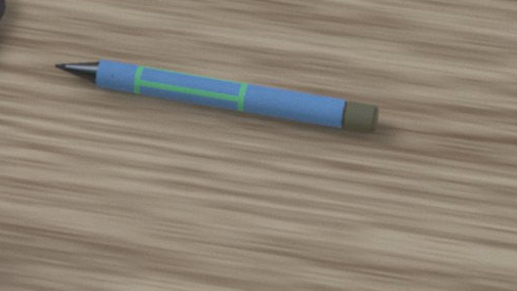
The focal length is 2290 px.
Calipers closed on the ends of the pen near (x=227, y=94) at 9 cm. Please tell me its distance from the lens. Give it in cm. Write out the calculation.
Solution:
Physical size = 9.0 cm (from the question)
Endpoints: (54, 65), (377, 119)
Size in pixels = sqrt((377 - 54)^2 + (119 - 65)^2) = 327 px
Distance = focal length * physical size / size in pixels = 2290 * 9.0 / 327 = 63.0 cm
